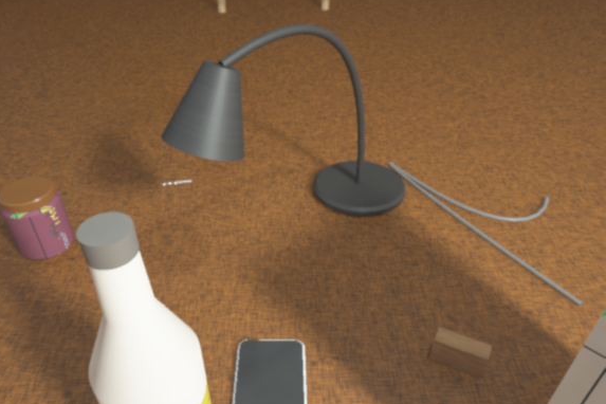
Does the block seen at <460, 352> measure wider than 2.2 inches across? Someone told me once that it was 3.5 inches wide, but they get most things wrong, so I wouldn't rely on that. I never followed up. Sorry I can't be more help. No
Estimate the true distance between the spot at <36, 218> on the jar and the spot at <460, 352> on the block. 22 inches
